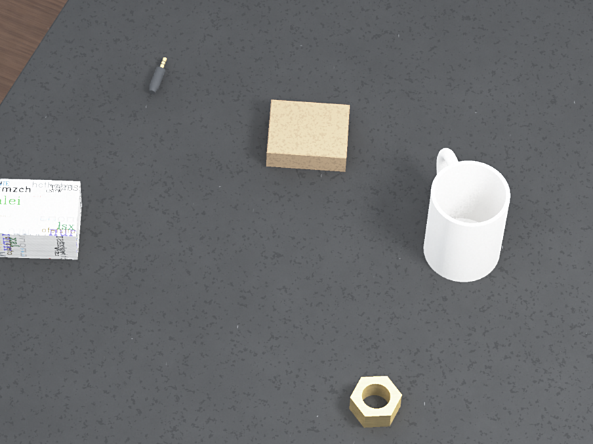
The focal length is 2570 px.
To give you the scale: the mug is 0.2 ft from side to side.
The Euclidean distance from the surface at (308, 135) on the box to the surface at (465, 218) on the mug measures 0.5 ft.
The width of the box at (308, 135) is 0.2 ft.
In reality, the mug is 0.2 ft wide.
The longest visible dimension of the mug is 0.3 ft.
